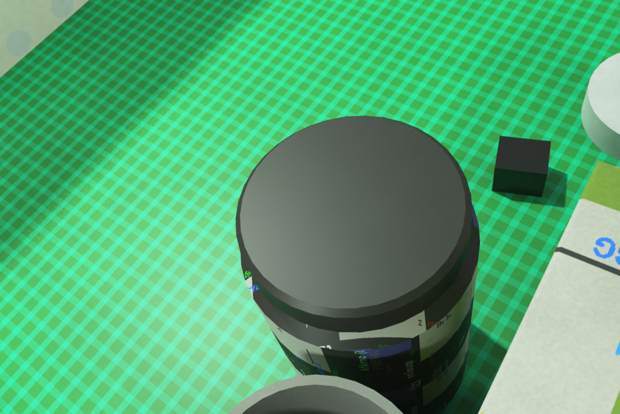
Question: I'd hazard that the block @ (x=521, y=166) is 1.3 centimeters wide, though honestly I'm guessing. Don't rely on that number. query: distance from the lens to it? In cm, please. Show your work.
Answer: Actual size ≈ 2.5 cm
Edges: (495, 162), (547, 169)
Size in the image = √((547 - 495)² + (169 - 162)²) = 52 px
Focal length ≈ 640 px
Distance from the camera = focal length · actual size / size in the image = 640 · 2.5 / 52 = 30.8 cm
